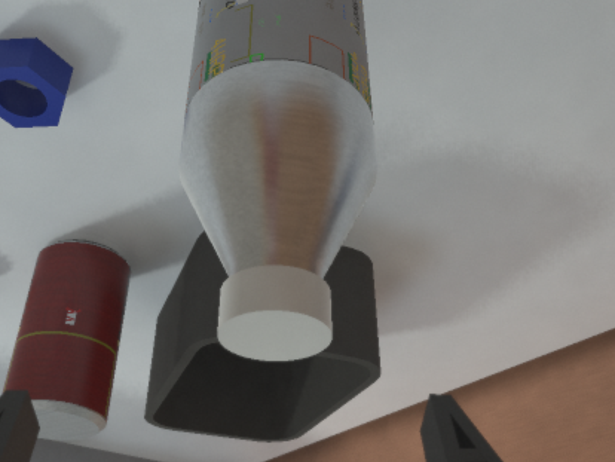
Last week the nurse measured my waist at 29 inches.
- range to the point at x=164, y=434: 31 inches
